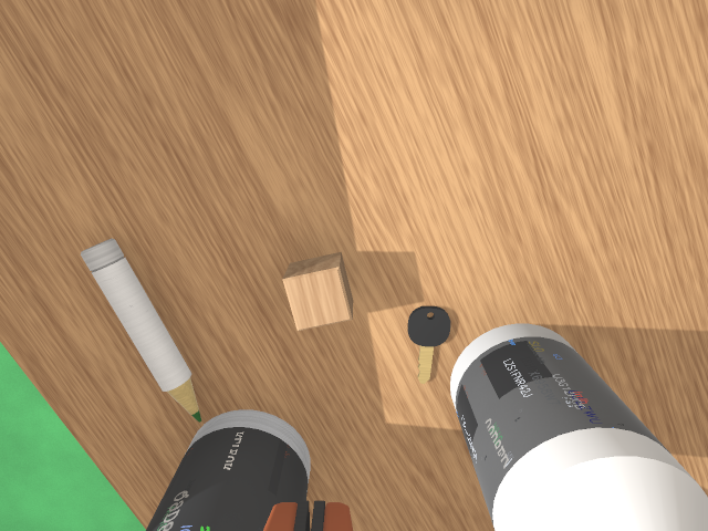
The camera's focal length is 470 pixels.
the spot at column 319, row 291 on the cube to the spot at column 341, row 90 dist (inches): 3.5
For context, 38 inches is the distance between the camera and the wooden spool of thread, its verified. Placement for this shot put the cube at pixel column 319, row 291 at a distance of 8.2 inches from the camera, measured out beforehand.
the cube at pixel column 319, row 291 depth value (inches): 8.2
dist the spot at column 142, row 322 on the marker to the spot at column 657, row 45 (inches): 10.2
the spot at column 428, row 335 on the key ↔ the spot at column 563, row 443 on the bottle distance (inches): 3.6
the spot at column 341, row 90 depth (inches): 8.2
